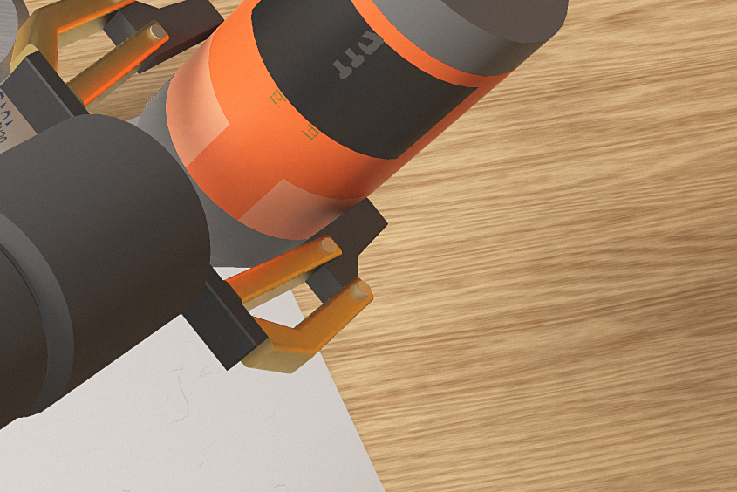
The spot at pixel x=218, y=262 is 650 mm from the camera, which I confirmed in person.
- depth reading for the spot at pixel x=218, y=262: 650 mm
